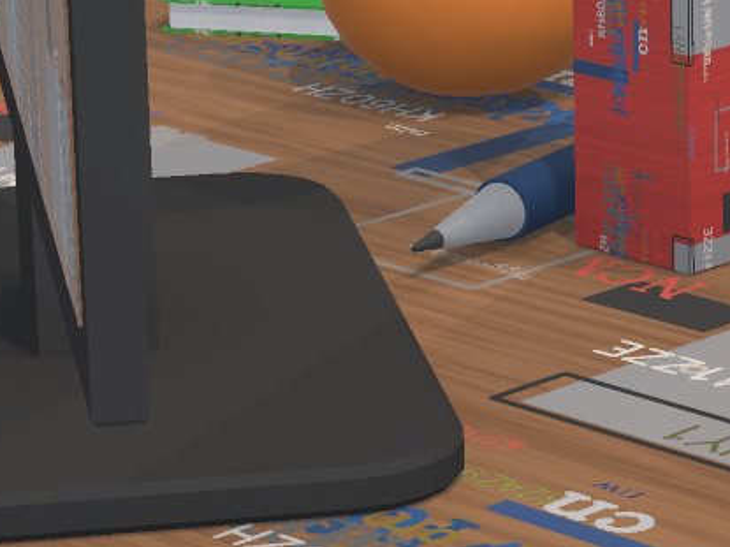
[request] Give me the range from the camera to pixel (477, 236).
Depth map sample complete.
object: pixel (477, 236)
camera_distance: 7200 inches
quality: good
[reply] It looks closer to 37.4 inches, so I'd double-check that 7200 inches.
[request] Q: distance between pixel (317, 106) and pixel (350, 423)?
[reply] They're about 11.4 inches apart.
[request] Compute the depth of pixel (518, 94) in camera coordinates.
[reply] About 43.3 inches.
